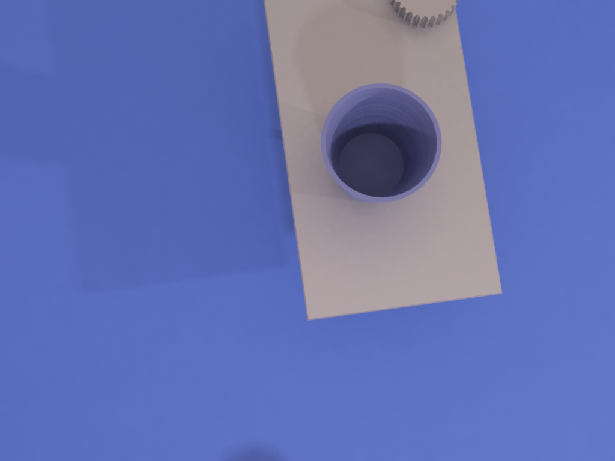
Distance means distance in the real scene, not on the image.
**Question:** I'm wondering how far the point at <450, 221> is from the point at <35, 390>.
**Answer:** 36.7 cm

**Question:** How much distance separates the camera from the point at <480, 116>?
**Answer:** 68.6 cm

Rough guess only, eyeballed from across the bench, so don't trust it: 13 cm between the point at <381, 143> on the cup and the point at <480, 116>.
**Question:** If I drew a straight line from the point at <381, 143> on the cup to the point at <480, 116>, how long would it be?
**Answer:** 14 cm

